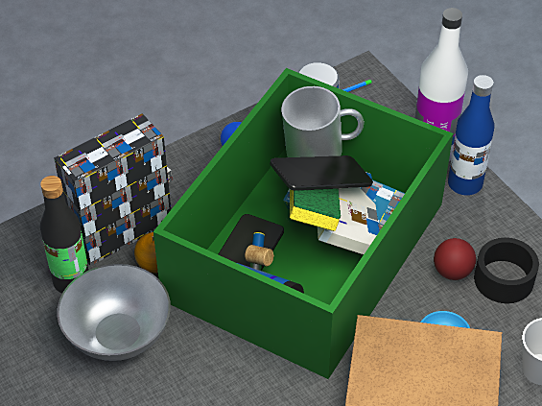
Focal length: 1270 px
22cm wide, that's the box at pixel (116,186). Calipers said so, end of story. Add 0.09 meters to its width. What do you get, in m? 0.31 meters
